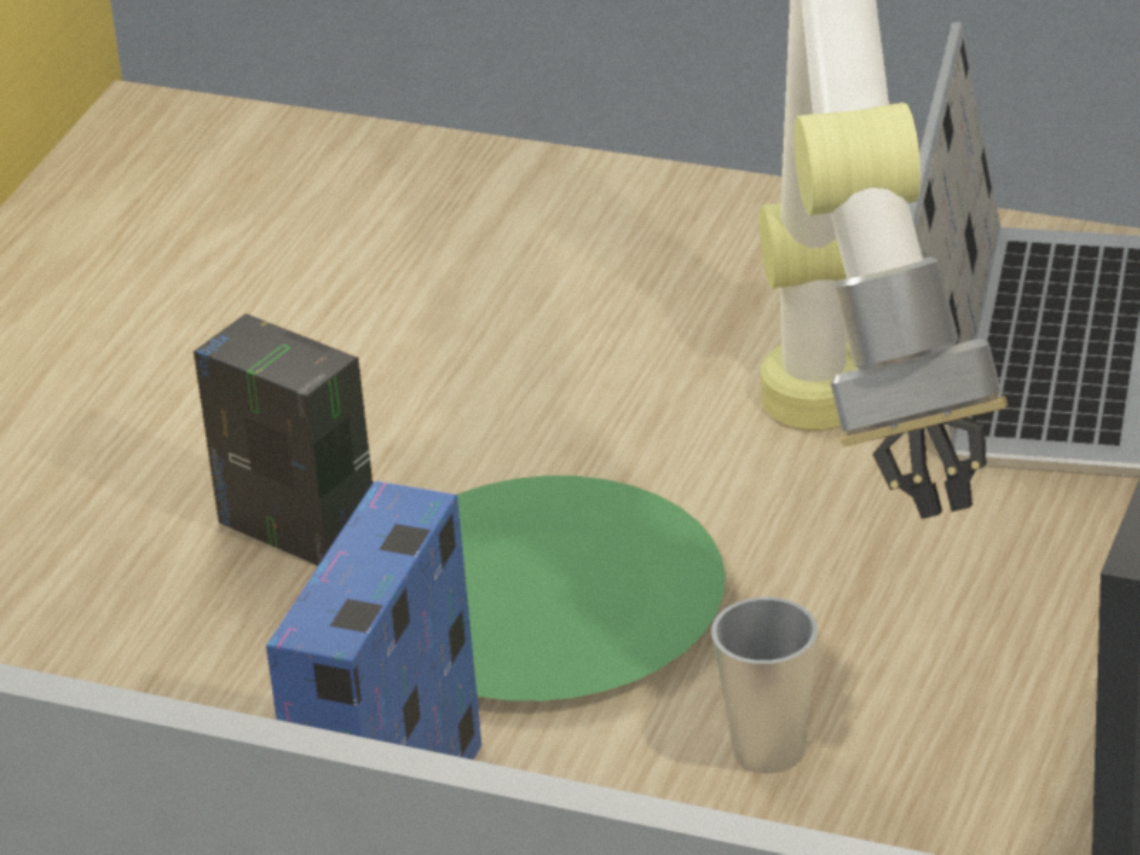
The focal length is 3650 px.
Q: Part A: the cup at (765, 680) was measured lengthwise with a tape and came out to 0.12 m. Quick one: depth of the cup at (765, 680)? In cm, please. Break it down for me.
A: Real span = 12.0 cm (as stated)
Edge pixels: (764, 597), (764, 773)
Span in pixels = 773 - 597 = 176 px
Distance = focal length * real span / span in pixels = 3650 * 12.0 / 176 = 248.9 cm
